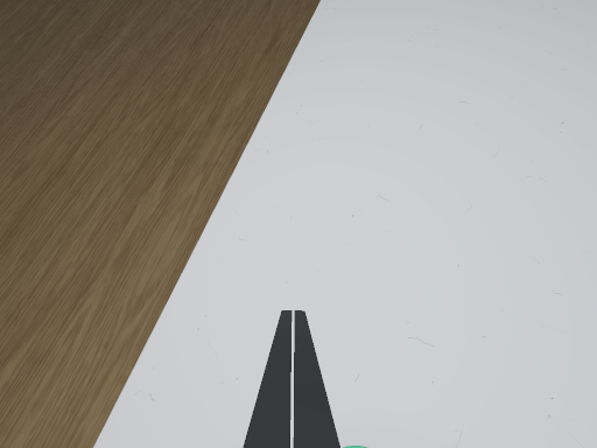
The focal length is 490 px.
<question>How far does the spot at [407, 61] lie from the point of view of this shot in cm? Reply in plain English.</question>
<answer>The camera is 53.2cm from the spot at [407, 61].</answer>
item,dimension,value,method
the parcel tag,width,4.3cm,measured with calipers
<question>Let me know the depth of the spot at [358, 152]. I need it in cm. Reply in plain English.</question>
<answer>Roughly 46.6cm.</answer>
